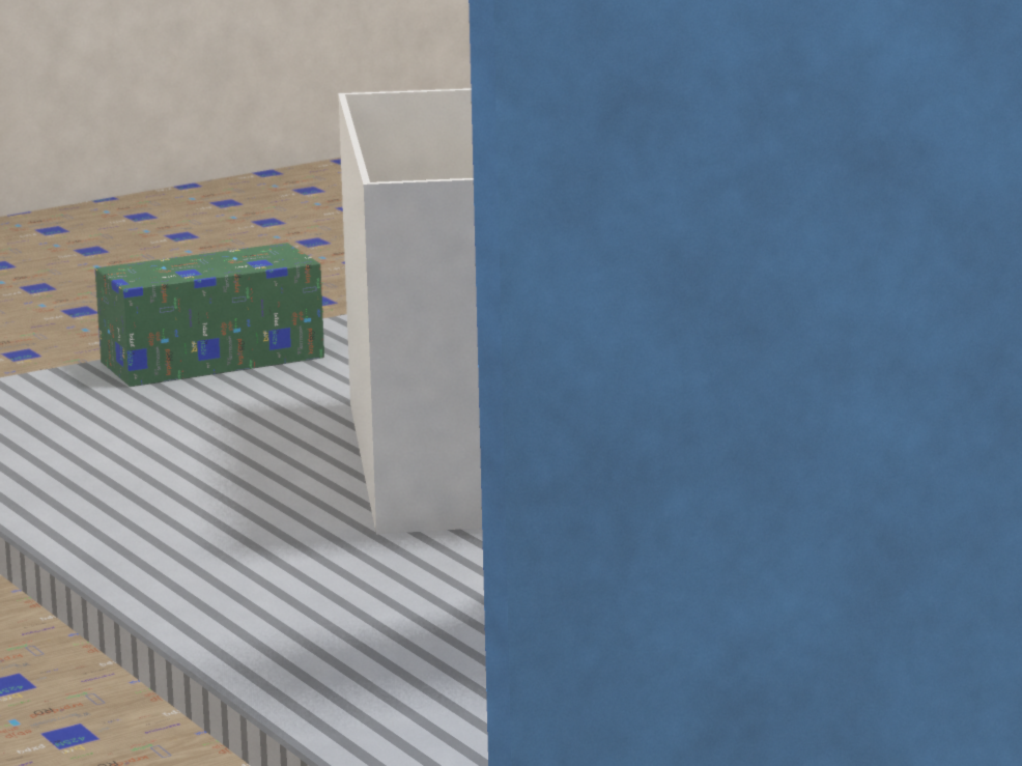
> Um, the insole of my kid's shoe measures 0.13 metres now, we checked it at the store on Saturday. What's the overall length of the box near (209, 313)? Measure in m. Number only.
0.16
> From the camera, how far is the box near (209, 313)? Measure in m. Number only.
2.12
